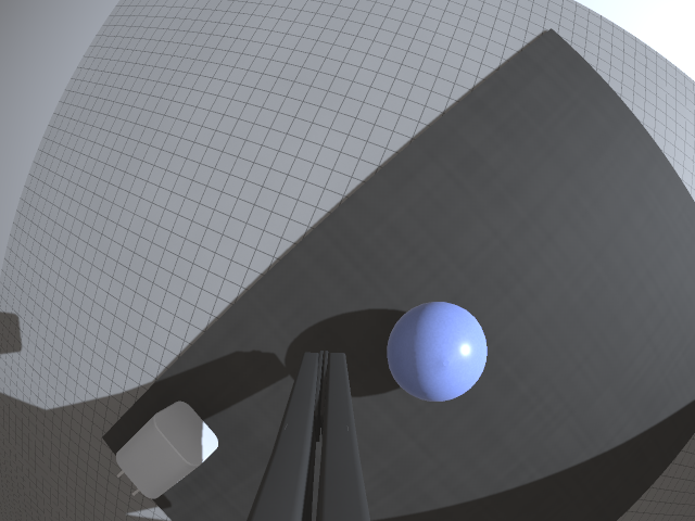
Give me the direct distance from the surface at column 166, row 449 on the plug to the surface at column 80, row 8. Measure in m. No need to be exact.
2.04 m
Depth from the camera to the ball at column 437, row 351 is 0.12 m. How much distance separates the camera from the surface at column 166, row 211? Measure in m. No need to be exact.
0.18 m
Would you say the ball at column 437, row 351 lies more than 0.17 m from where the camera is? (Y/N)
N
